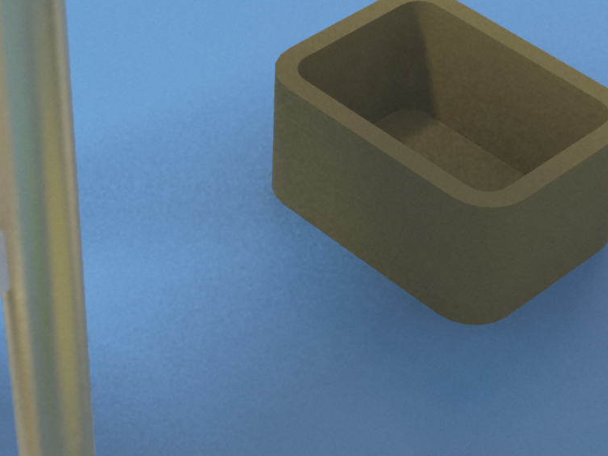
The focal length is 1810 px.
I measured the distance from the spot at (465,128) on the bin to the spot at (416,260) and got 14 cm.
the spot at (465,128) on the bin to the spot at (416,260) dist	14 cm.
